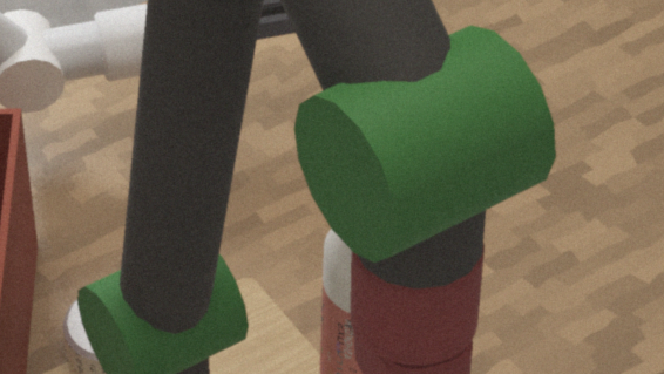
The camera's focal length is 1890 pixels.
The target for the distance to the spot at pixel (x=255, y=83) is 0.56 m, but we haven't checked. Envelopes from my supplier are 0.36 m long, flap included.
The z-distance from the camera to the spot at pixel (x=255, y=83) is 1.85 m.
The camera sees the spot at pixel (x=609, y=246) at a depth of 1.7 m.
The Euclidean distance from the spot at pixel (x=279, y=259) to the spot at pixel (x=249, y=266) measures 0.03 m.
